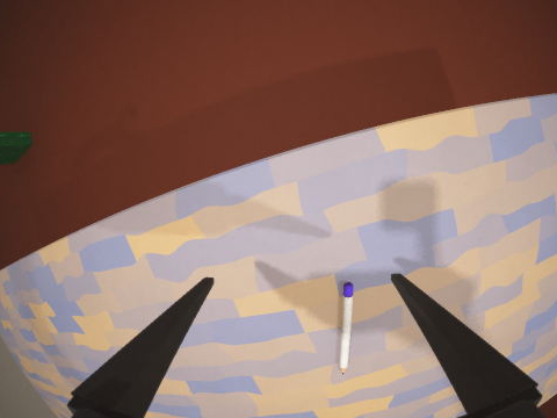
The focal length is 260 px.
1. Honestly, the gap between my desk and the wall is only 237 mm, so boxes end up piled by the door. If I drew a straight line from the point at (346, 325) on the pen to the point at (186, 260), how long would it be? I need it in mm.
approx. 141 mm
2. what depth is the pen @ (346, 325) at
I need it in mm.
approx. 192 mm
